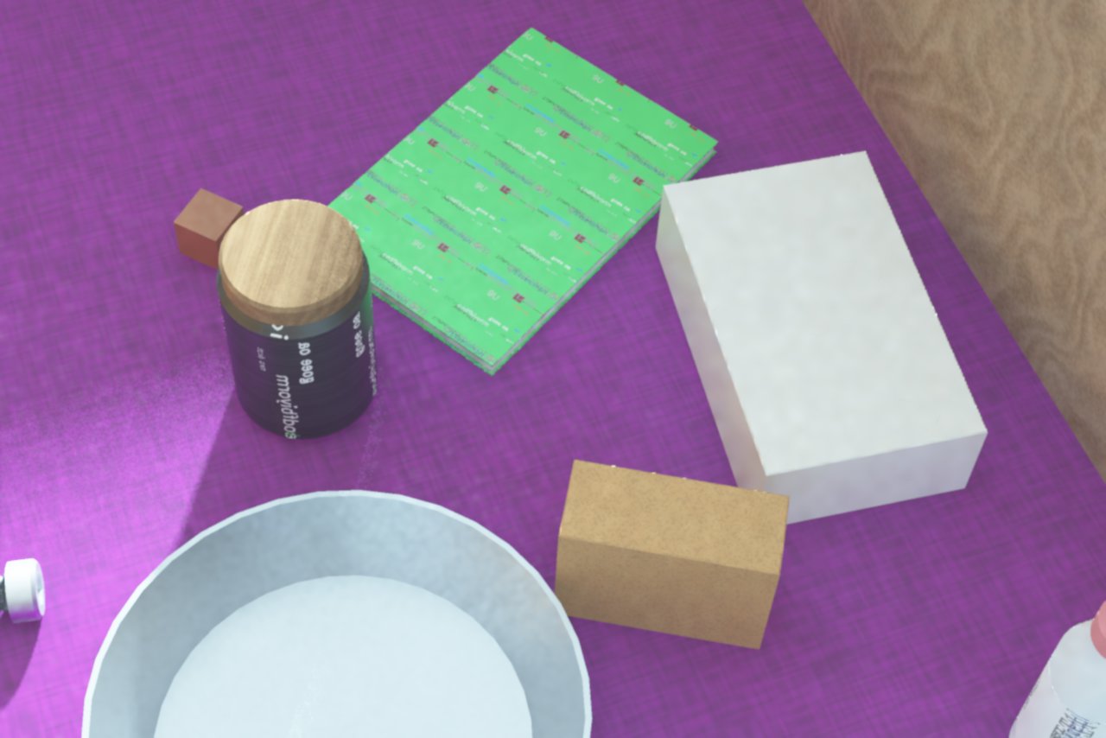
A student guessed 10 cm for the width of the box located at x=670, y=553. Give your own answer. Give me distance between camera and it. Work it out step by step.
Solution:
Physical size ≈ 10.7 cm
Edges: (559, 535), (780, 573)
Size in pixels = √((780 − 559)² + (573 − 535)²) = 224 px
Focal length ≈ 1920 px
Depth = focal length × physical size / size in pixels = 1920 × 10.7 / 224 = 91.7 cm
